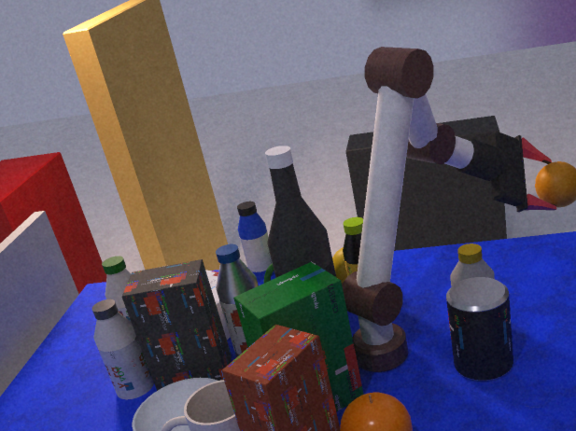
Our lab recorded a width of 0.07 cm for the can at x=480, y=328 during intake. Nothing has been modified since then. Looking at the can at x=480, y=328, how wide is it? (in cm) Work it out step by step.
0.07 cm can't be right, so I'll go by the picture.
Depth ≈ 84.4 cm
Endpoints: (450, 331), (511, 327)
Size in pixels = √((511 - 450)² + (331 - 327)²) = 61 px
Focal length ≈ 710 px
Actual size = depth · size in pixels / focal length = 84.4 · 61 / 710 = 7.3 cm
